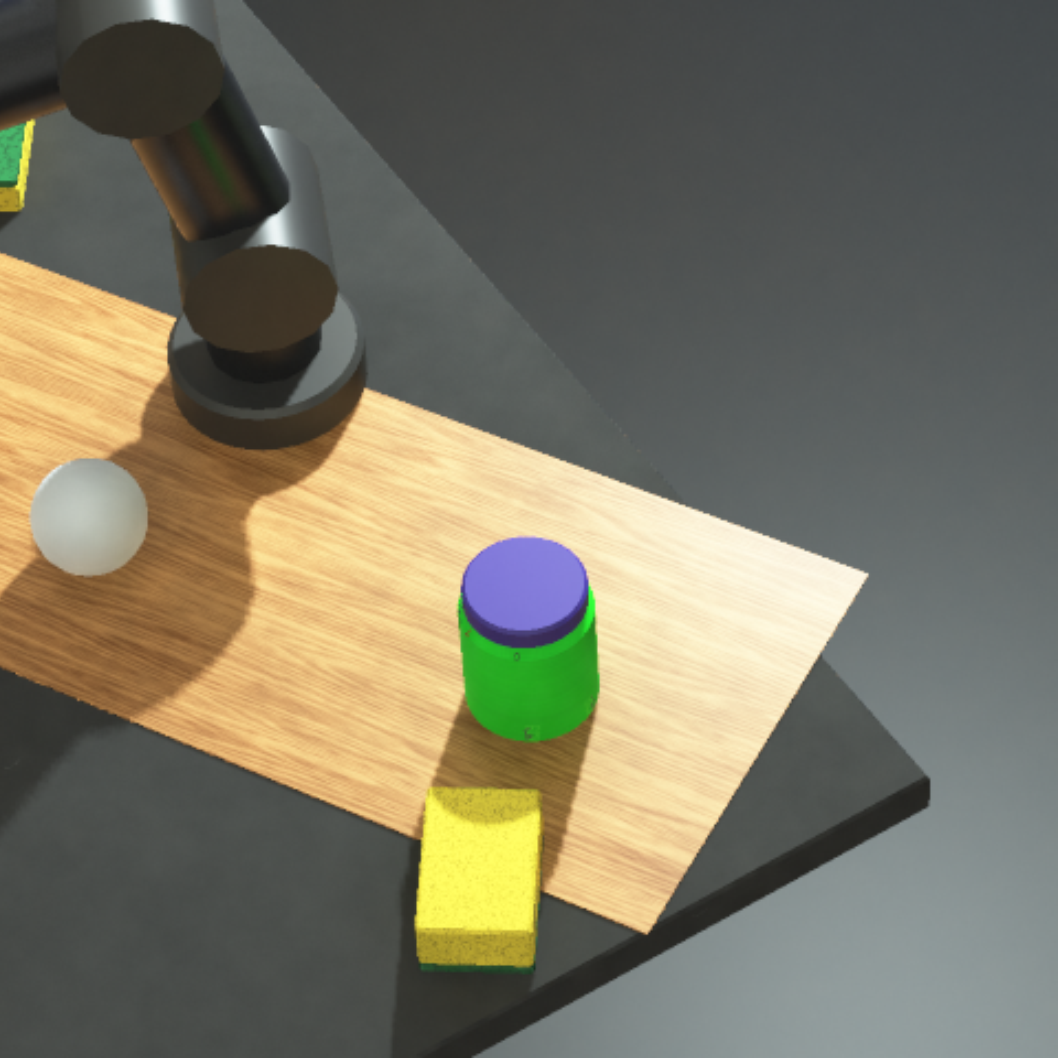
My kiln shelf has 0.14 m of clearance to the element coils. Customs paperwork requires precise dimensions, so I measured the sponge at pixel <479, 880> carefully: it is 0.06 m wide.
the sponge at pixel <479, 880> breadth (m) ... 0.06
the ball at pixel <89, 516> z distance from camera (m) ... 2.46
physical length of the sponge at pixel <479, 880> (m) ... 0.09
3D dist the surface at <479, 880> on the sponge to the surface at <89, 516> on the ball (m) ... 0.31
